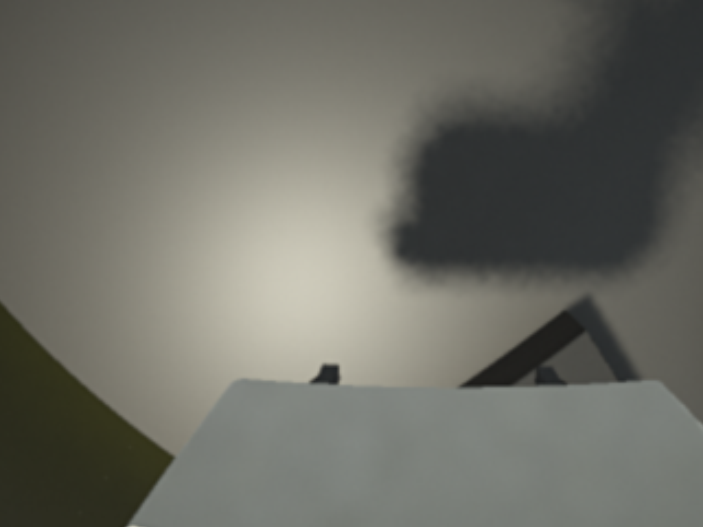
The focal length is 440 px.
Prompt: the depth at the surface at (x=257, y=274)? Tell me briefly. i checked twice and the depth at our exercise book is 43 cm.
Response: Roughly 24.1 cm.

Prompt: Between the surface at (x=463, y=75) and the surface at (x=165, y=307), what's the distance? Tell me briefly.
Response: That's roughly 21.4 cm.

